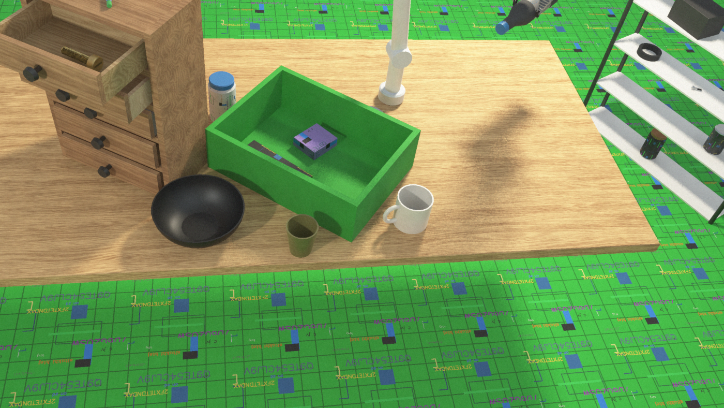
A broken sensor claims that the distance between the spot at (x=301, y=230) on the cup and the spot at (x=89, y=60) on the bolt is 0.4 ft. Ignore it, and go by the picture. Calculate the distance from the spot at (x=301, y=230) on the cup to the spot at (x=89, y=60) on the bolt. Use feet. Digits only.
1.8
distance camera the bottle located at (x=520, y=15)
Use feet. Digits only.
5.8
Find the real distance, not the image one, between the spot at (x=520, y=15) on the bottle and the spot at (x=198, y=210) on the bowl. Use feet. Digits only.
3.1
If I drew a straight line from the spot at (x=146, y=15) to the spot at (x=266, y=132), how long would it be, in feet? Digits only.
1.7
